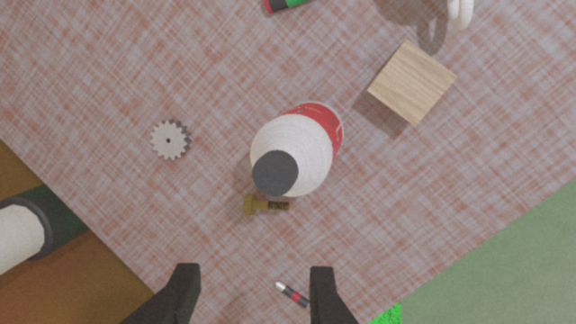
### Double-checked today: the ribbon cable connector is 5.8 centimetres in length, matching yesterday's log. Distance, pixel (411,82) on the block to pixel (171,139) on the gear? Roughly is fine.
roughly 26 centimetres

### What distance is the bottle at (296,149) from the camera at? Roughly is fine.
roughly 29 centimetres

